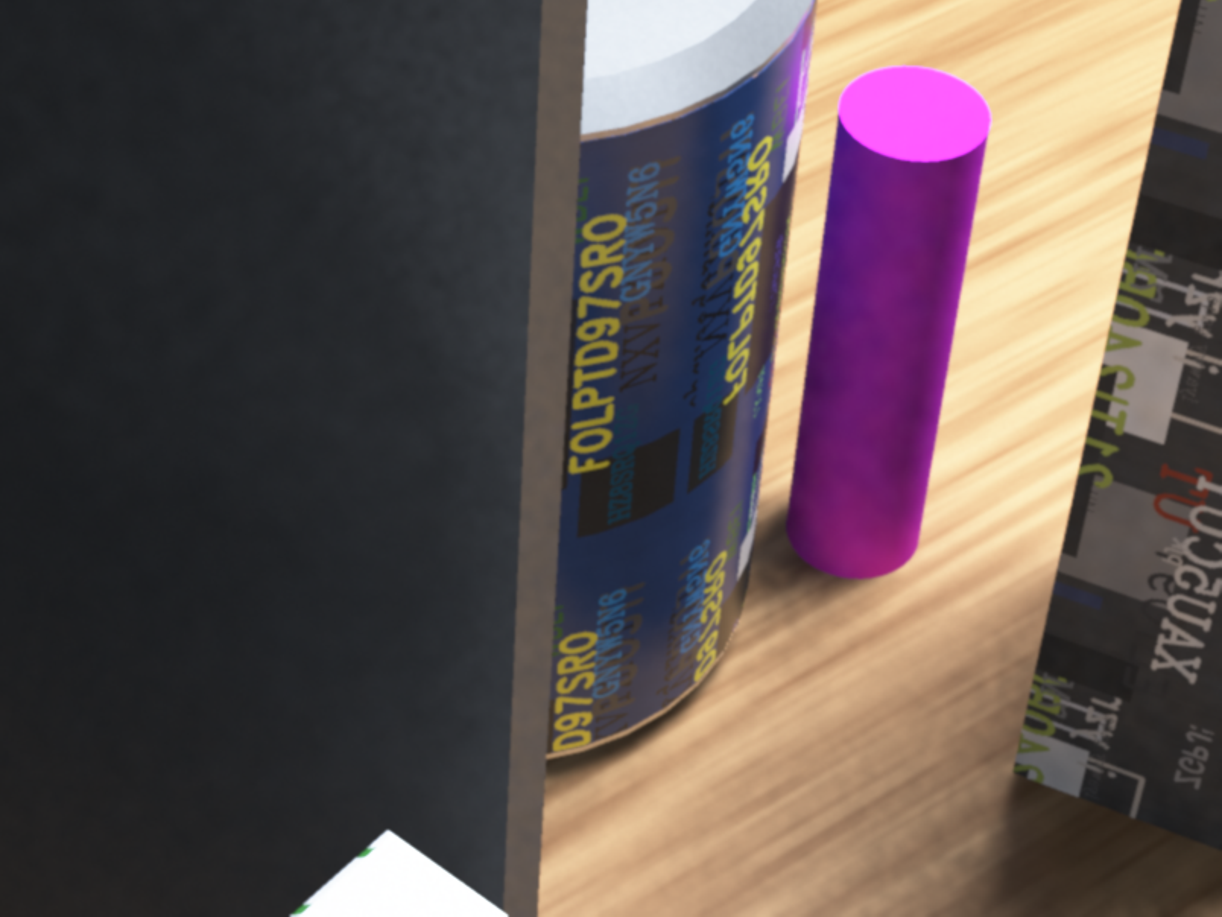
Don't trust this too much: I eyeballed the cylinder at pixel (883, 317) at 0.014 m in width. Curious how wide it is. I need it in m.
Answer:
0.018
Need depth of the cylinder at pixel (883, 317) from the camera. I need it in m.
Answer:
0.391
